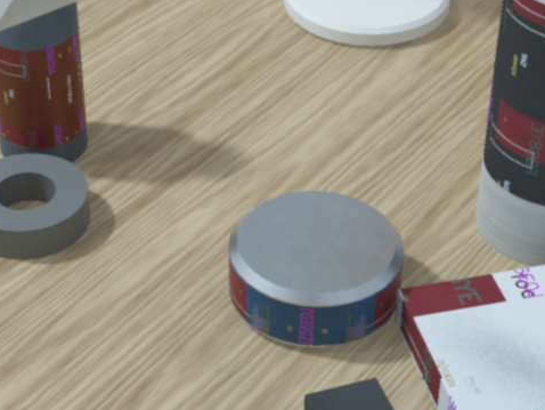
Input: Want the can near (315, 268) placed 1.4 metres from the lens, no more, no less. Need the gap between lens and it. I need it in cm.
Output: 71.7 cm or so.
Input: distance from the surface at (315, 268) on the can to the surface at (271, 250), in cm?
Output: It's about 2.4 cm.
